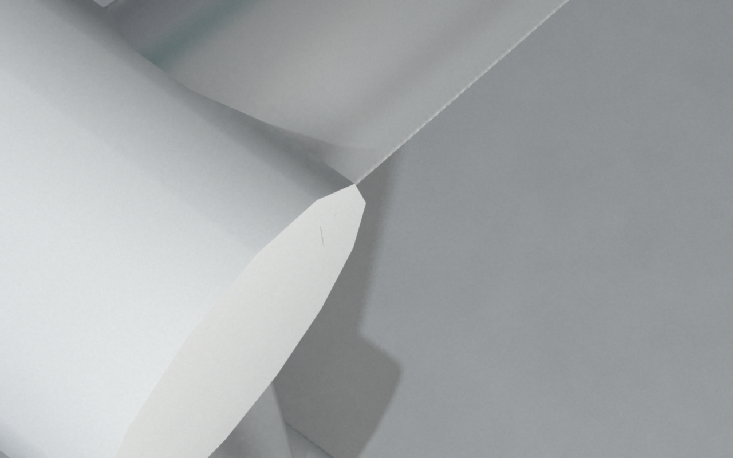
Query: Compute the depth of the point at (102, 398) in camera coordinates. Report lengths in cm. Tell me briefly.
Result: 26.3 cm from the camera.
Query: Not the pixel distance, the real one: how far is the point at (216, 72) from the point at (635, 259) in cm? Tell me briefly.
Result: approx 71.4 cm
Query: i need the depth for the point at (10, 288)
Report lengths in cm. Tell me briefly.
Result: Roughly 26.7 cm from the viewpoint.
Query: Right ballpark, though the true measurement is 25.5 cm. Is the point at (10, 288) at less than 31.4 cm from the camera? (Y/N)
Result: Y.
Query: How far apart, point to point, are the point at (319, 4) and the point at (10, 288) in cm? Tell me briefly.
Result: I get 9.4 cm.
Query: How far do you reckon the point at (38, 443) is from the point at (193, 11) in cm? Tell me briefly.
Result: 9.7 cm
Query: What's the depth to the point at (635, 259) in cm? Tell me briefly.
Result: 92.8 cm from the camera.
